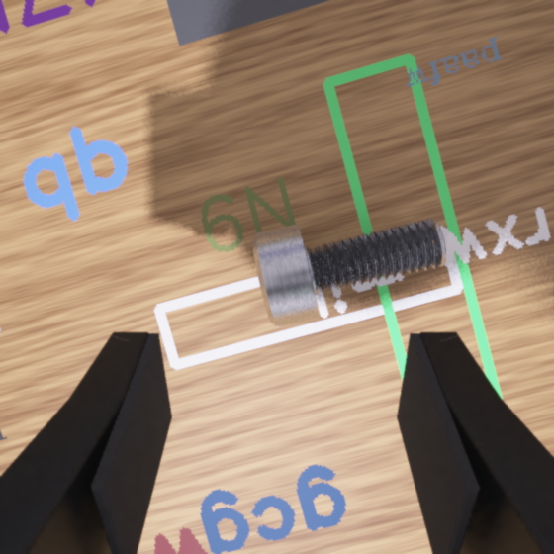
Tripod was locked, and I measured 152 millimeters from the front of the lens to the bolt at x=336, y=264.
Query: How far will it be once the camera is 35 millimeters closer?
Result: 117 millimeters.
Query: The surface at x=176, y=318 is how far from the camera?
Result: 175 millimeters.
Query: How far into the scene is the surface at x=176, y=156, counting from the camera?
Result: 171 millimeters.
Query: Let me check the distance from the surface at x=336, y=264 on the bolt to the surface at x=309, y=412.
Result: 57 millimeters.
